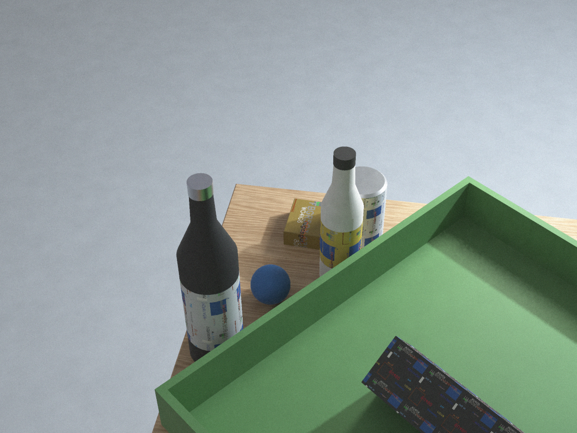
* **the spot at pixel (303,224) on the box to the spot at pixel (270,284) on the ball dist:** 15.6 centimeters
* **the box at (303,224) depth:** 130.8 centimeters
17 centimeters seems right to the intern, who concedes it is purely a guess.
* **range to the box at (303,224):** 130.8 centimeters
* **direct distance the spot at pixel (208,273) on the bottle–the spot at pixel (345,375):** 25.2 centimeters
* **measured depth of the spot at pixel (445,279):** 125.3 centimeters
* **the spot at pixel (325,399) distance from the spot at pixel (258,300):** 18.4 centimeters
